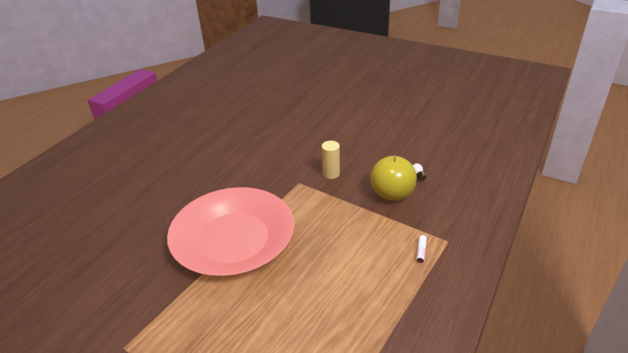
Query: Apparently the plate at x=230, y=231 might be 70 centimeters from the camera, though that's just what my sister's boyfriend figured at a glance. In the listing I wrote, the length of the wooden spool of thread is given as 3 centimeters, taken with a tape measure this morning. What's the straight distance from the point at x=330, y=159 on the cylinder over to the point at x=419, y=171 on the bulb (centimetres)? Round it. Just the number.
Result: 15
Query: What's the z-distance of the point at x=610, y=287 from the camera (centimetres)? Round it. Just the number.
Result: 174
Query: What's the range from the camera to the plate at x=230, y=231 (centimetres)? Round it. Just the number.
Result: 76
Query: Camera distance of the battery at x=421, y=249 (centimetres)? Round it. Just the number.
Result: 71
